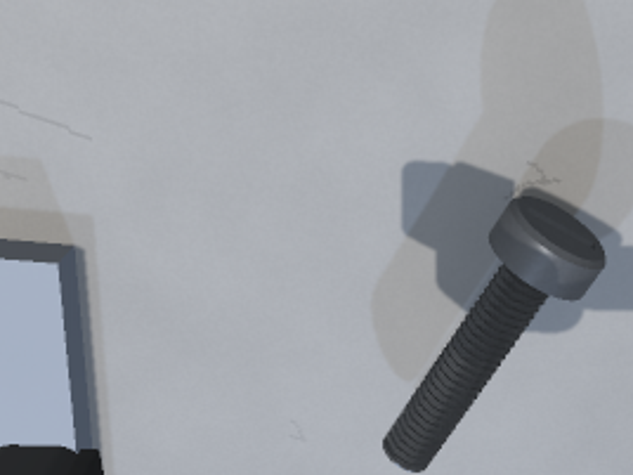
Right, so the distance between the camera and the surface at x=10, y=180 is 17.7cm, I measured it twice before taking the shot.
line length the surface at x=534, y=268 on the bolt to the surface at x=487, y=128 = 2.4cm
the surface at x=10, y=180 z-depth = 17.7cm
